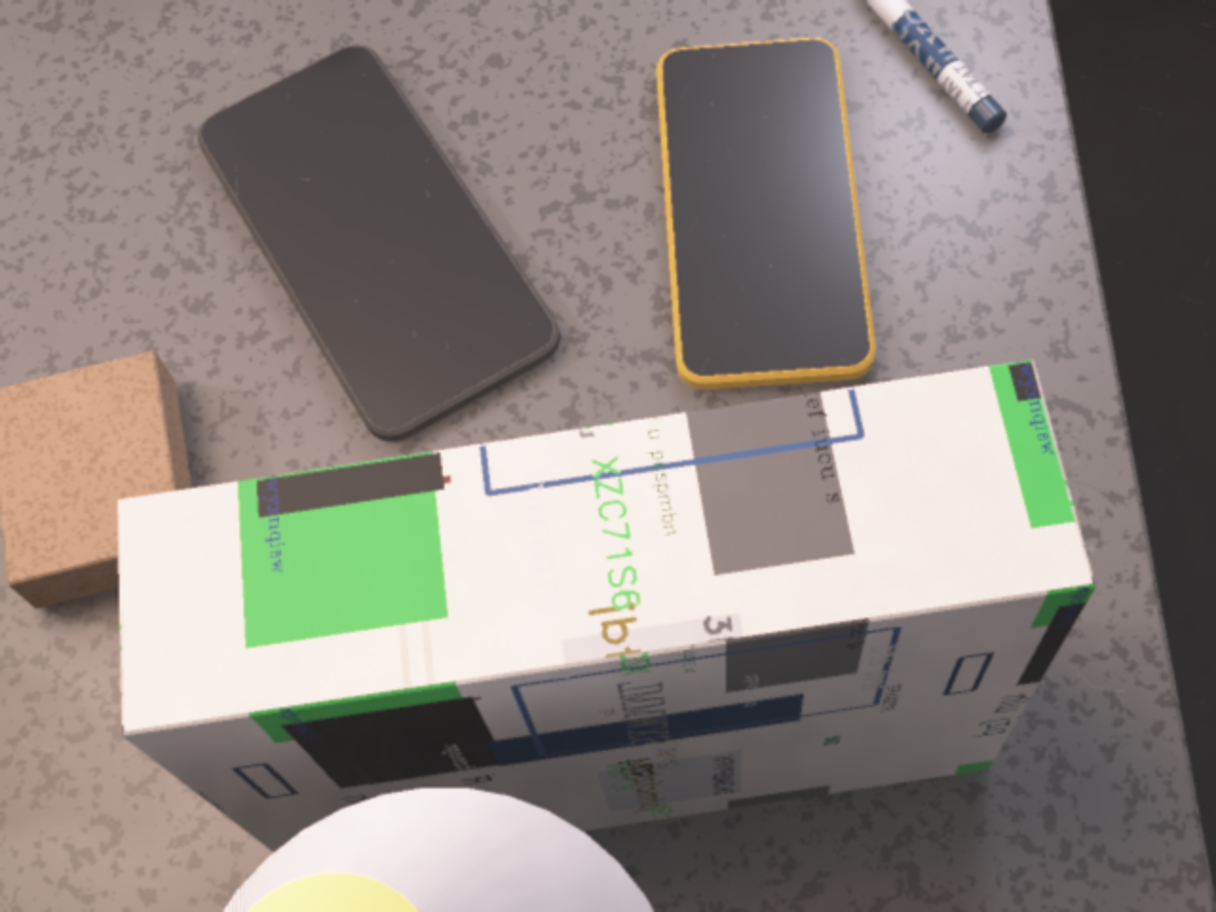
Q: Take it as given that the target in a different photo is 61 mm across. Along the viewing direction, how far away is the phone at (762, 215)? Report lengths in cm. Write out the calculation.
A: Actual span ≈ 6.9 cm
Endpoints: (667, 221), (857, 206)
Span in the image = sqrt((857 - 667)^2 + (221 - 206)^2) = 191 px
Focal length ≈ 1670 px
Distance from the camera = focal length * actual span / span in the image = 1670 * 6.9 / 191 = 60.3 cm
